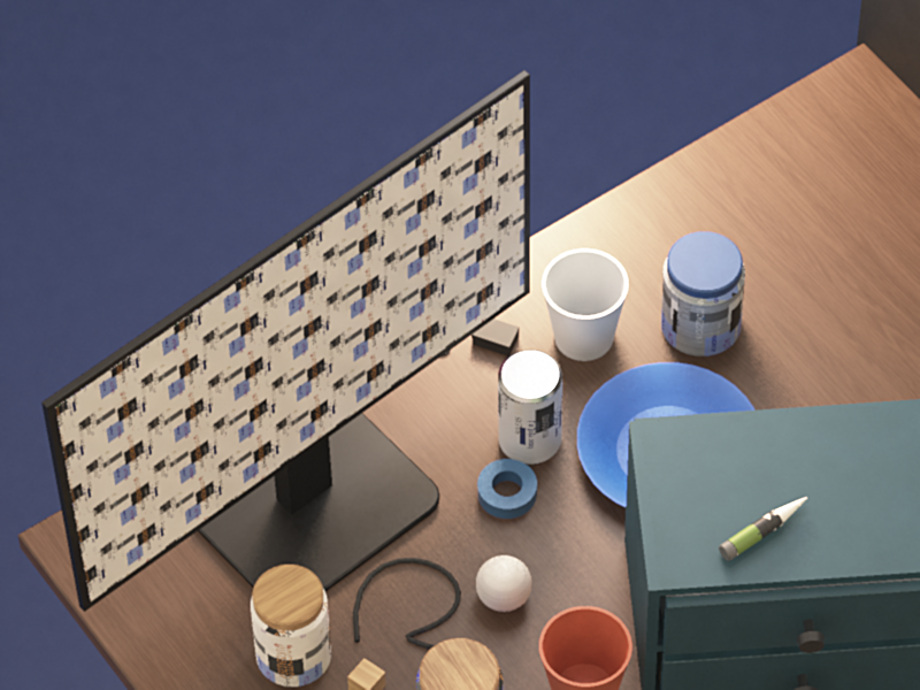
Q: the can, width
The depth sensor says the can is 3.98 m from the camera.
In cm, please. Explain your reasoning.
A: Depth ≈ 398.0 cm, as given
Edges: (498, 407), (561, 407)
Size in pixels = 561 - 498 = 63 px
Focal length ≈ 3880 px
Physical size = depth · size in pixels / focal length = 398.0 · 63 / 3880 = 6.5 cm
